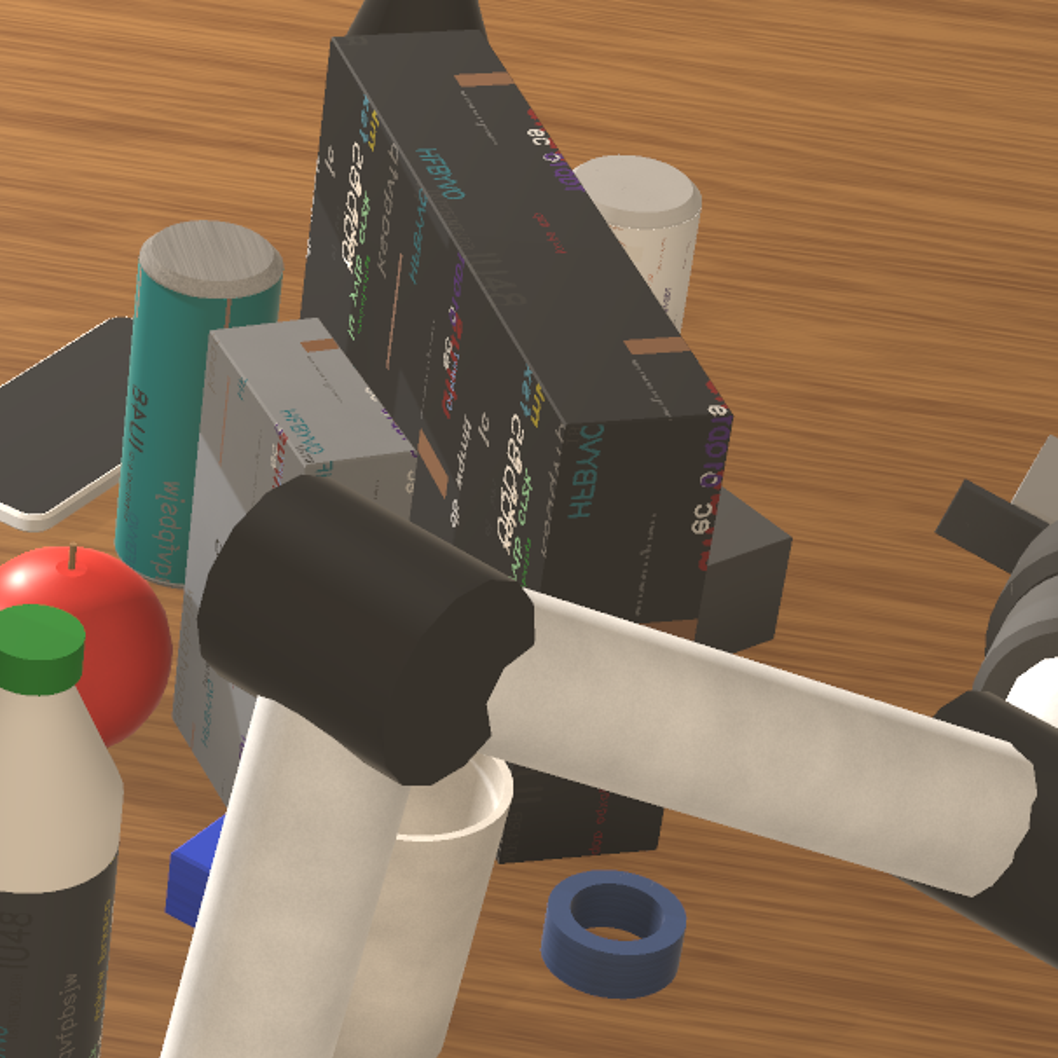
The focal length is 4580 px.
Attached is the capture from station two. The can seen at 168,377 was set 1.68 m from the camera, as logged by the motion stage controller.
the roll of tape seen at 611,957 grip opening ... 0.05 m.
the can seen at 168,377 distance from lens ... 1.68 m.
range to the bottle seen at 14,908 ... 1.4 m.
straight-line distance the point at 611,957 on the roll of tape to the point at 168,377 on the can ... 0.29 m.
